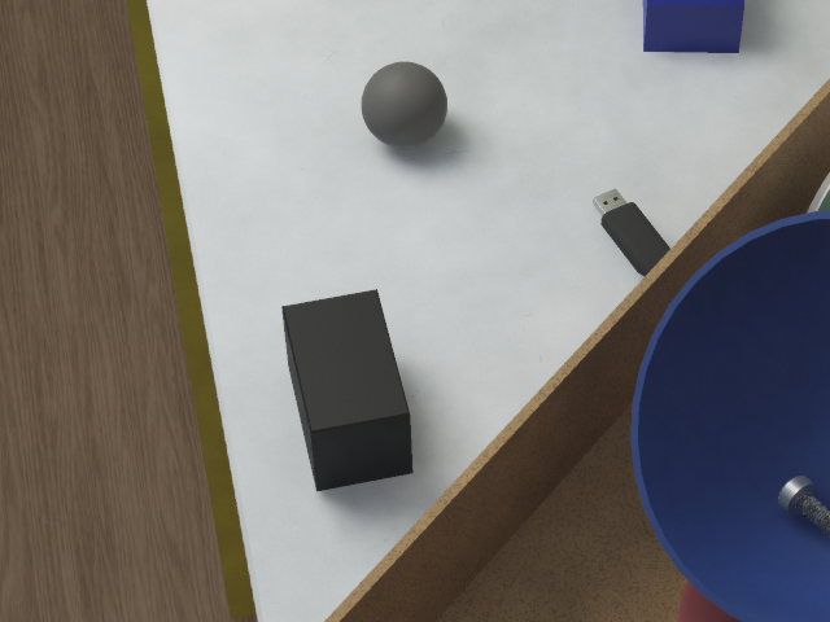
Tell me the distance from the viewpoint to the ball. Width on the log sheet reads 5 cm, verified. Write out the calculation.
Actual span ~ 5.0 cm (as stated)
Edge pixels: (362, 104), (446, 104)
Span in pixels = 446 - 362 = 84 px
Focal length ~ 2300 px
Depth = focal length * actual span / span in pixels = 2300 * 5.0 / 84 = 136.9 cm
